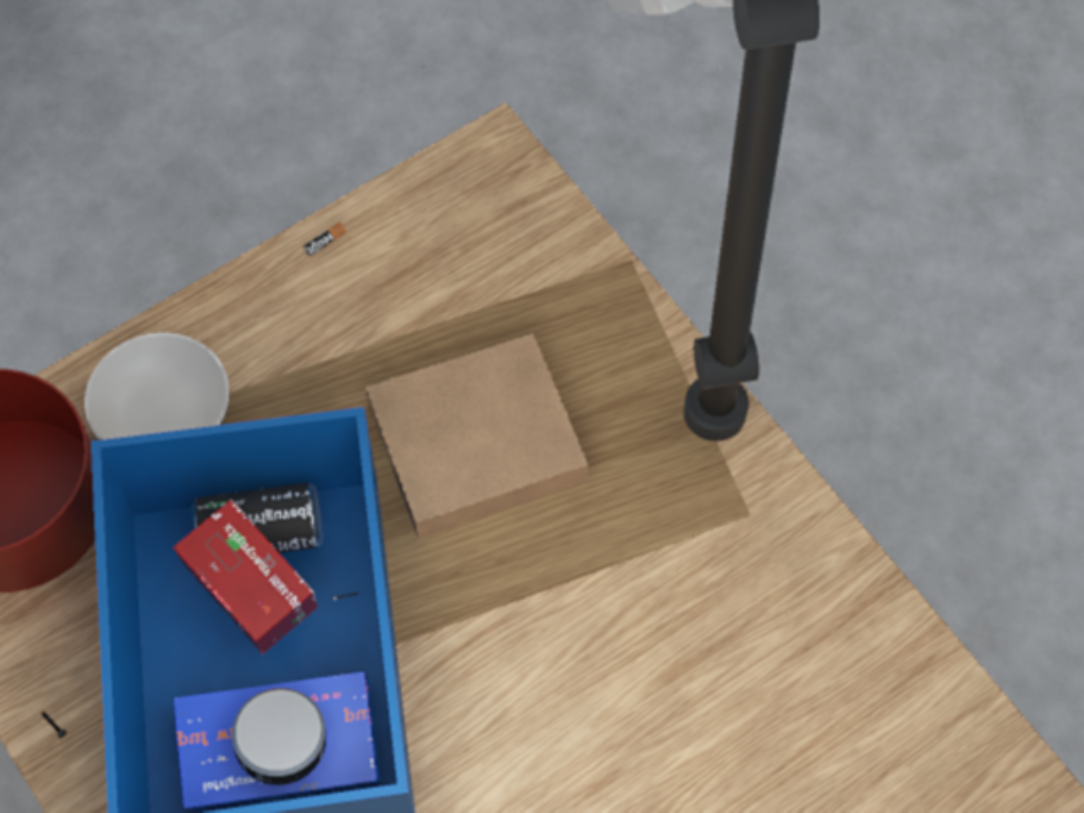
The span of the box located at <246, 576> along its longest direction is 0.4 ft.
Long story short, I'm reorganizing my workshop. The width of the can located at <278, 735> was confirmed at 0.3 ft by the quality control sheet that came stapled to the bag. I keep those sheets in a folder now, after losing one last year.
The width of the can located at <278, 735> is 0.3 ft.
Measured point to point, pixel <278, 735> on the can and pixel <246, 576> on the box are 0.5 ft apart.
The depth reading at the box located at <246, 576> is 6.2 ft.
